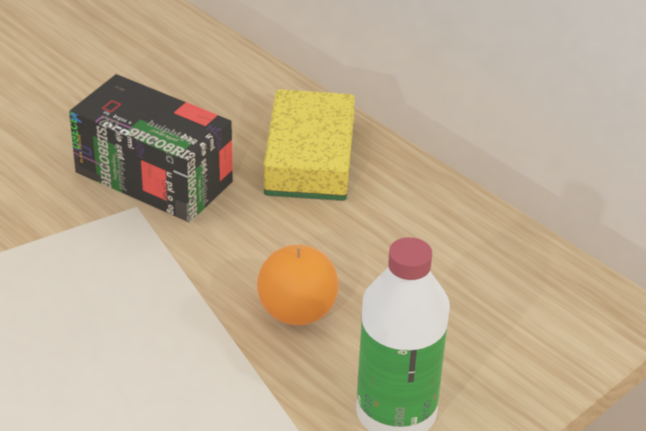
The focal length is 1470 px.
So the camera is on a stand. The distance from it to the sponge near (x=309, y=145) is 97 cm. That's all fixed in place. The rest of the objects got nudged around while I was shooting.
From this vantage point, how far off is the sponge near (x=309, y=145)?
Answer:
97 cm
